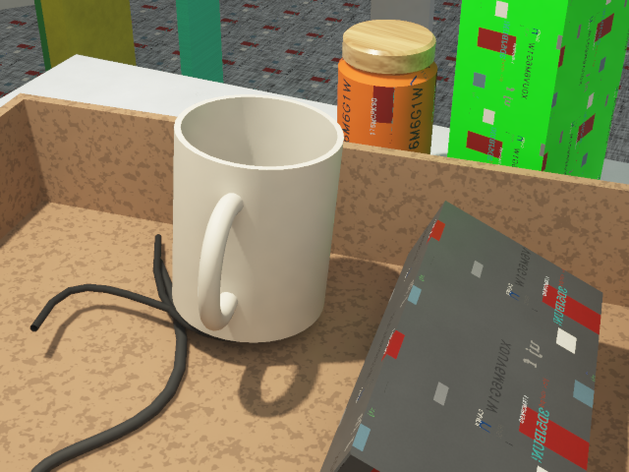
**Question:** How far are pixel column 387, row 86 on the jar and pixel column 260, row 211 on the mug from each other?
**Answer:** around 157 millimeters

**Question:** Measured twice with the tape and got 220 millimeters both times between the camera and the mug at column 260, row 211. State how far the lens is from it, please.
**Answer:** 220 millimeters

